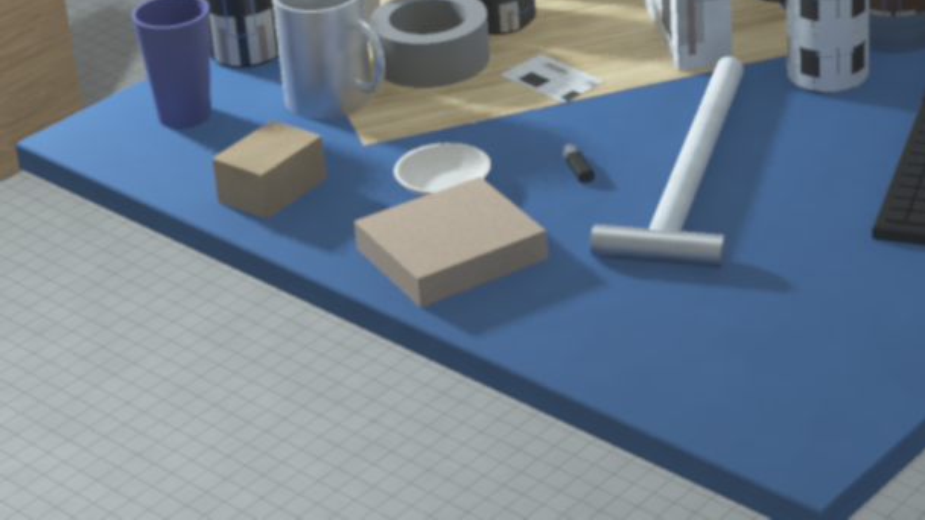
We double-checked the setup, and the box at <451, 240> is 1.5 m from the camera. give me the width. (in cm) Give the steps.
Depth: about 150.0 cm (given)
Edges: (379, 267), (524, 214)
Apparent size = sqrt((524 - 379)^2 + (267 - 214)^2) = 154 px
Focal length: about 2420 px
Physical size = depth * apparent size / focal length = 150.0 * 154 / 2420 = 9.5 cm
